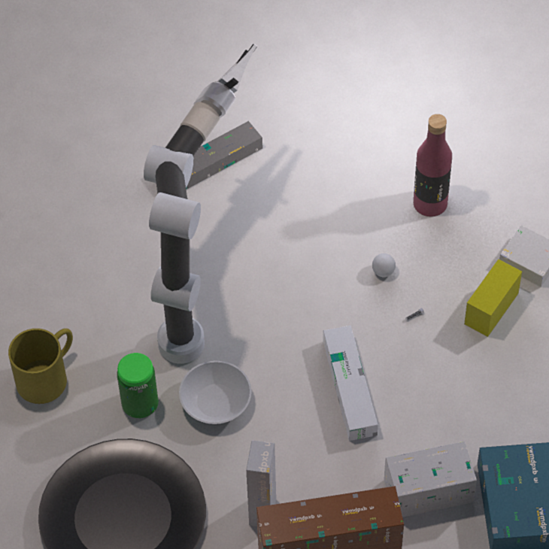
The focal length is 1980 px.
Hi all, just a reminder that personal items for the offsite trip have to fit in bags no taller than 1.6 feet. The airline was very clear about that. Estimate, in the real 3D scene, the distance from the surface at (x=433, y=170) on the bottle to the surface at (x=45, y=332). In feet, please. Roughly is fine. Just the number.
2
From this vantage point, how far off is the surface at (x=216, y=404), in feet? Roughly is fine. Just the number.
11
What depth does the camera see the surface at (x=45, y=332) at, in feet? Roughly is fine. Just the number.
10
